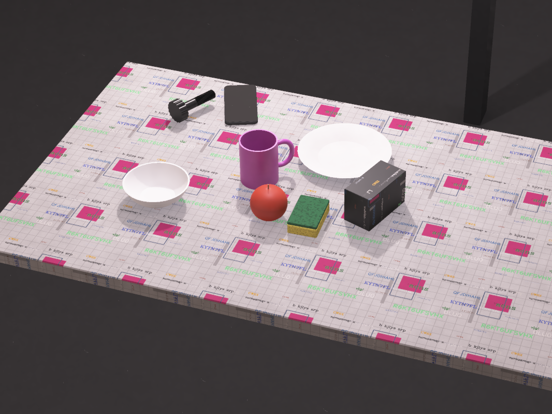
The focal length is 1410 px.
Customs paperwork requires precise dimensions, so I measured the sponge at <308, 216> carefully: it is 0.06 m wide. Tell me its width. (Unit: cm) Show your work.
Physical size = 6.0 cm, as given
Answer: 6.0 cm
